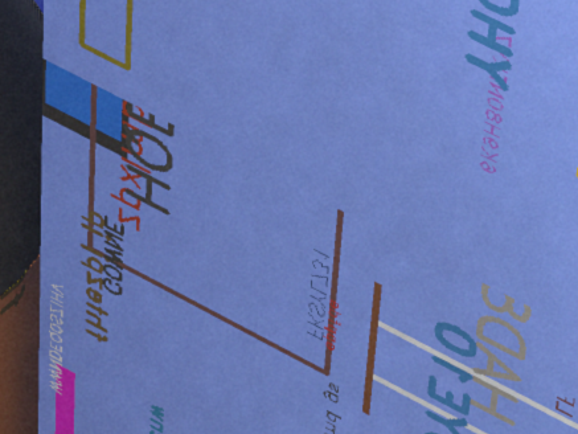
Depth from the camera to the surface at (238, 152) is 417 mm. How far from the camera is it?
417 mm.
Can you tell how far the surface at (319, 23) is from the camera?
398 mm.
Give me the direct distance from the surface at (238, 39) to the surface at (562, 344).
46 mm.
